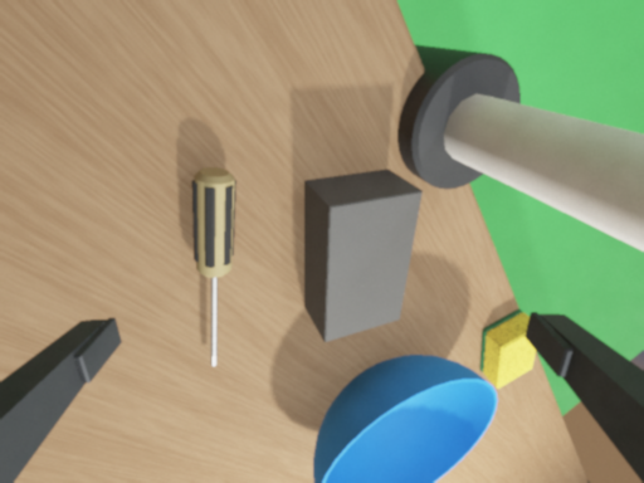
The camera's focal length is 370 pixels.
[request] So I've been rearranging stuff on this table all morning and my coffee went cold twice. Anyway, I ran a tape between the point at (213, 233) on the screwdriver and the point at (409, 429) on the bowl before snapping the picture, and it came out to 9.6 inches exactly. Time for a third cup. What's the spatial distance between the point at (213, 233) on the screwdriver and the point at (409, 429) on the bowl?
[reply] 9.6 inches.
